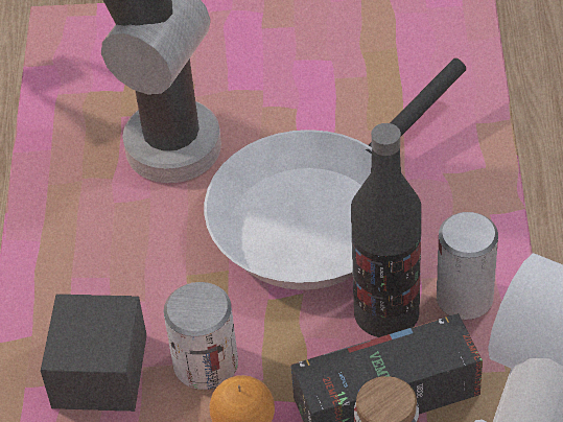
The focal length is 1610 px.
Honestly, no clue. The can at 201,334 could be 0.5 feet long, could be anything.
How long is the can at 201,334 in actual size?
about 0.4 feet
